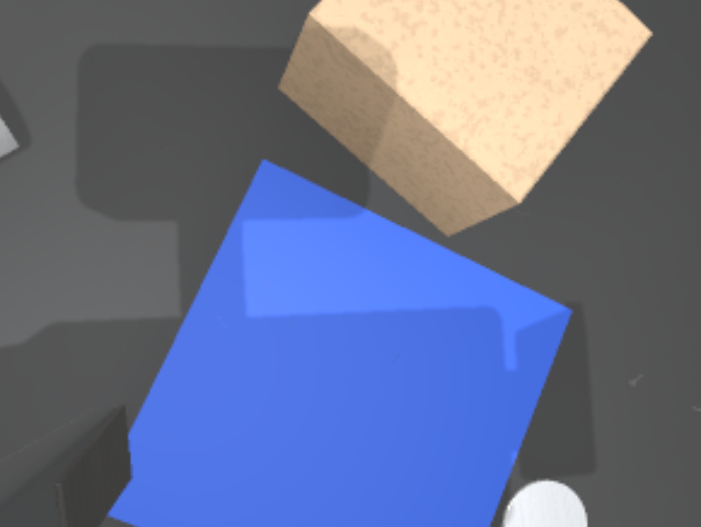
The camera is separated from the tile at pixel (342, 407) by 9.6 inches.
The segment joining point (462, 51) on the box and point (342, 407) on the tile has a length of 3.9 inches.
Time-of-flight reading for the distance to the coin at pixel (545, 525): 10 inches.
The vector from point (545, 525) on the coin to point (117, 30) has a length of 7.1 inches.
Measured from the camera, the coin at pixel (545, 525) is 10 inches away.
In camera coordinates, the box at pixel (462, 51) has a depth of 8.1 inches.
